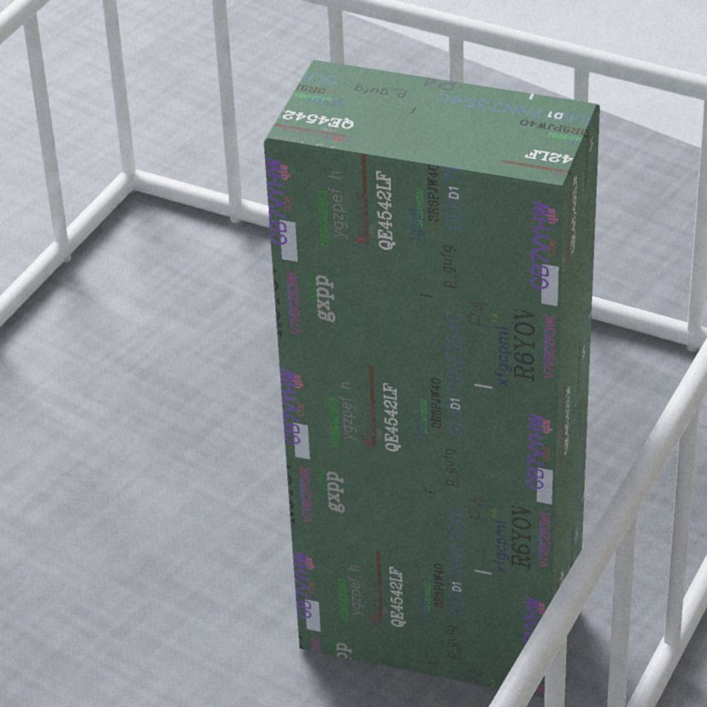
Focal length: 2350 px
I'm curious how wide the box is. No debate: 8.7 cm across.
8.7 cm
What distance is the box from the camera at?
Approximately 63.3 cm
